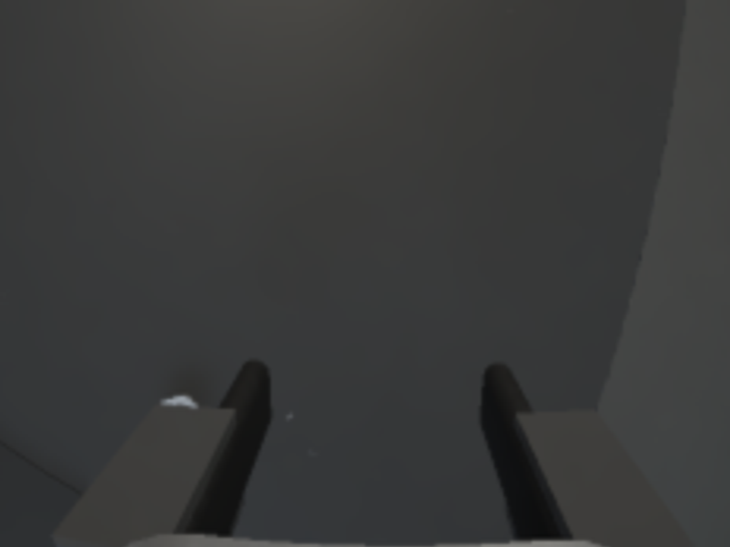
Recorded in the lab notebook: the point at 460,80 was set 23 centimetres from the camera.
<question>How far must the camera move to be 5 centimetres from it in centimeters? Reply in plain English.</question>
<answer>It works out to 18 centimetres.</answer>
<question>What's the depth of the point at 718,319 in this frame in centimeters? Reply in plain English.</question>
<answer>It's 121.5 centimetres away.</answer>
